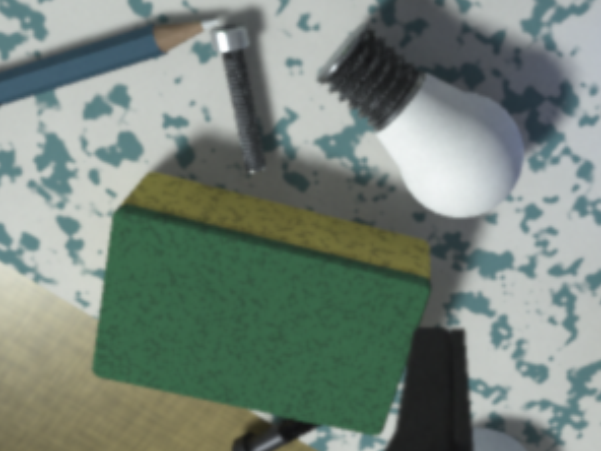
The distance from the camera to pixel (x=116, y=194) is 29.9 cm.
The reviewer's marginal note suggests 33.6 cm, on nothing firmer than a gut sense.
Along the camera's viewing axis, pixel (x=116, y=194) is 29.9 cm out.
